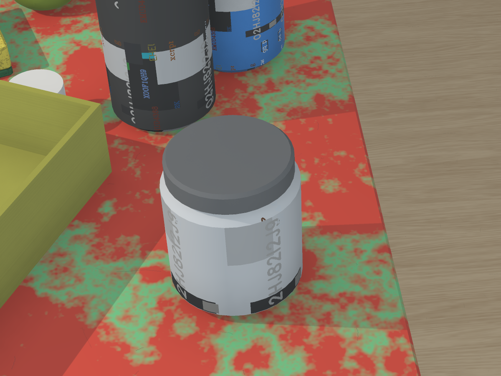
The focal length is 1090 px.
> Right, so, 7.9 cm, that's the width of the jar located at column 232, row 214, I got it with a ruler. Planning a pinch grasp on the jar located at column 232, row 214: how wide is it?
7.9 cm
